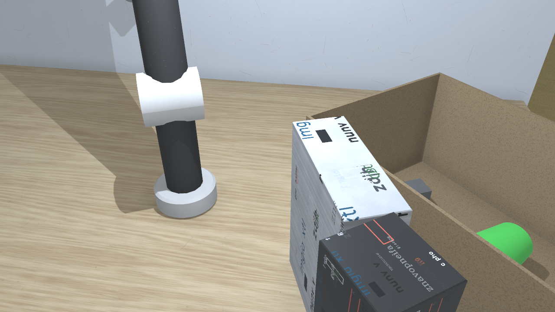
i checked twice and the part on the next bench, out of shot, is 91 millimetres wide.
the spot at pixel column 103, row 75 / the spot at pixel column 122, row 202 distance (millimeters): 523
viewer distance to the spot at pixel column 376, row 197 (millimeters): 351
